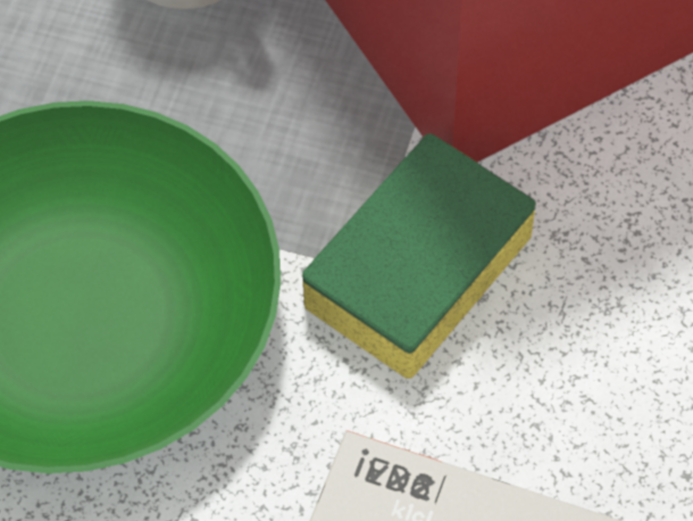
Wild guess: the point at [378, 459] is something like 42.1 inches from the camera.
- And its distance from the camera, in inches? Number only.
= 34.7
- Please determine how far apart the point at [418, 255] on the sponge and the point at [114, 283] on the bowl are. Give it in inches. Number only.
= 5.7
